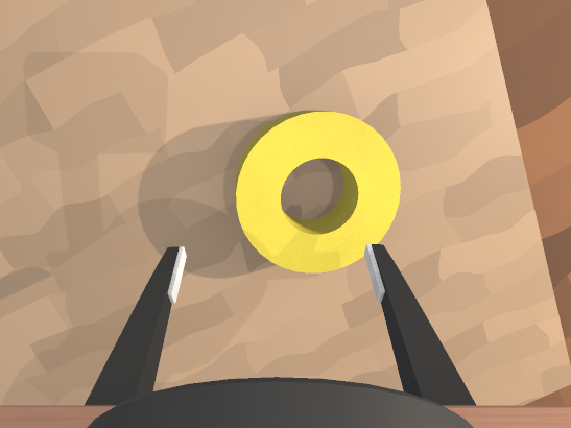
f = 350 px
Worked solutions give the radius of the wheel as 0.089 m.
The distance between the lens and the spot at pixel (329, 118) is 0.134 m.
